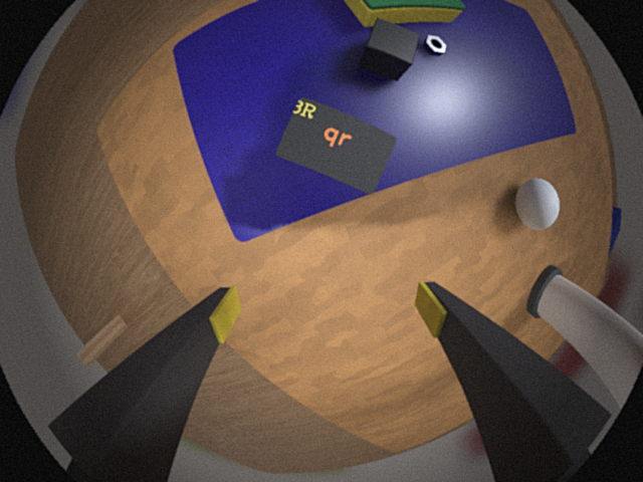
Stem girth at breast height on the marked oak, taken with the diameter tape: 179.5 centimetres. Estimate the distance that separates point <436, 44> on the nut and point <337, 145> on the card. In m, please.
0.154 m
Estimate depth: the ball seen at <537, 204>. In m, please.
0.129 m
